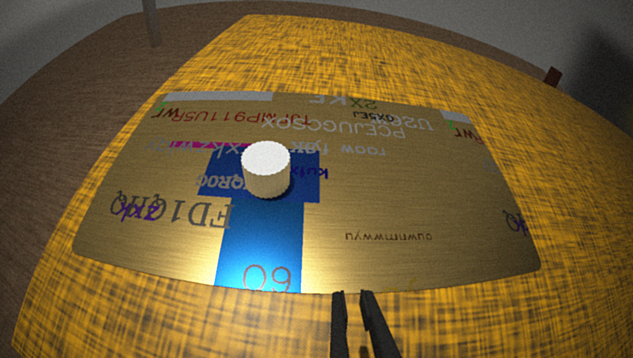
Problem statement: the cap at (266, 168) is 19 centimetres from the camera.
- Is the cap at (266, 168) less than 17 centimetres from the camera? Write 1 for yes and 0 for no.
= 0
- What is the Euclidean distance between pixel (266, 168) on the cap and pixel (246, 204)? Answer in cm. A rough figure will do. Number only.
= 4
